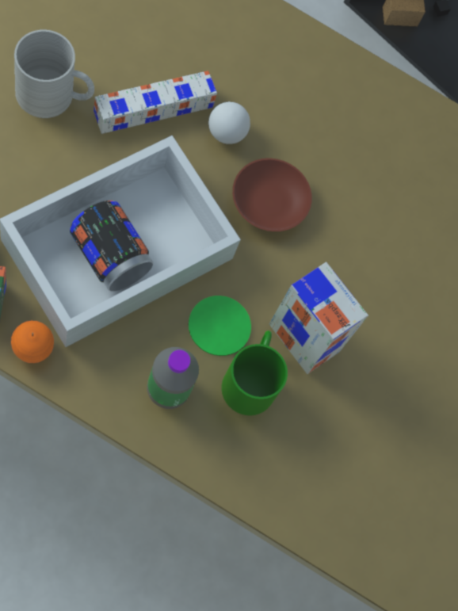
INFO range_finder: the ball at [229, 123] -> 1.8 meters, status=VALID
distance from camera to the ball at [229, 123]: 1.8 meters.
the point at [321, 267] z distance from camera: 1.6 meters.
